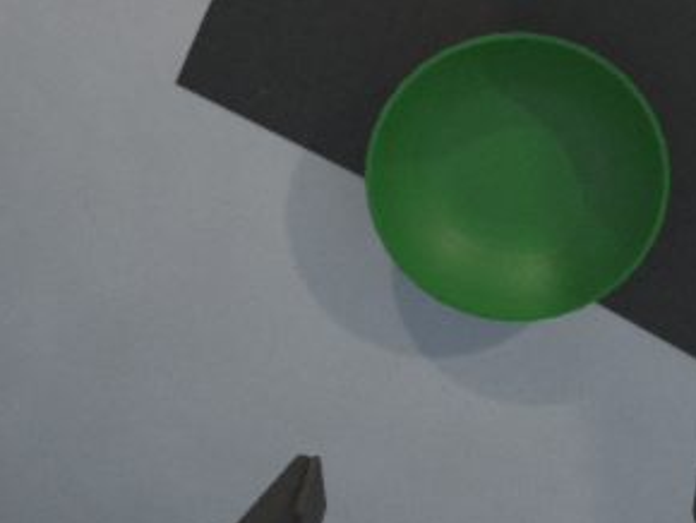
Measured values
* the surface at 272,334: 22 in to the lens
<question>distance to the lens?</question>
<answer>22 in</answer>
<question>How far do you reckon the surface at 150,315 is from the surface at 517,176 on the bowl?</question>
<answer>about 10.2 in</answer>
